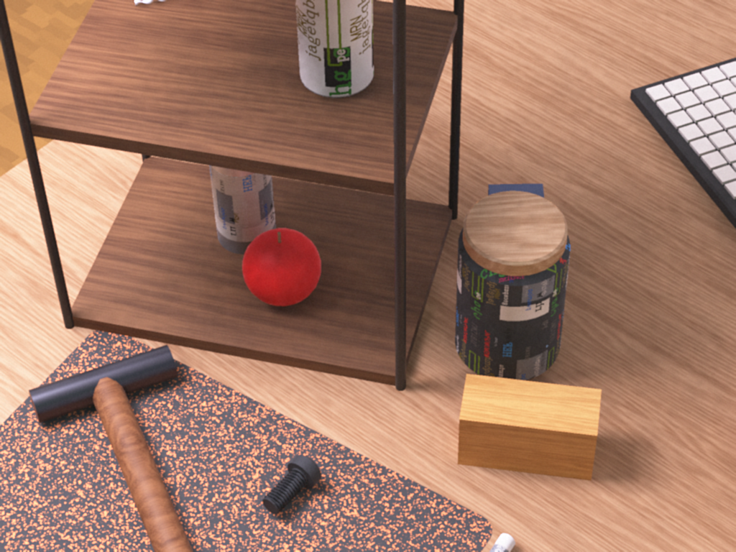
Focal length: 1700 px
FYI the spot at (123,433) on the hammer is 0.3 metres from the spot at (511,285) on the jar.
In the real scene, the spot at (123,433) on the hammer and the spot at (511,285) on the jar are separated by 0.3 metres, point to point.
